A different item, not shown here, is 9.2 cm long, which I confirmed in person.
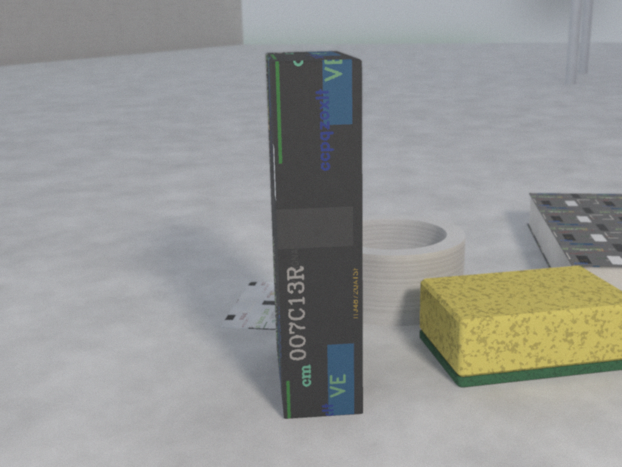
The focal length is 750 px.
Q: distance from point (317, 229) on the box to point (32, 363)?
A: Close to 20.8 cm.
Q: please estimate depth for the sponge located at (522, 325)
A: Its depth is about 39.8 cm.
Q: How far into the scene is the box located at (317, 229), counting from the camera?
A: Its depth is about 34.9 cm.
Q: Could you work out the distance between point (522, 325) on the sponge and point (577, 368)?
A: Approximately 4.5 cm.
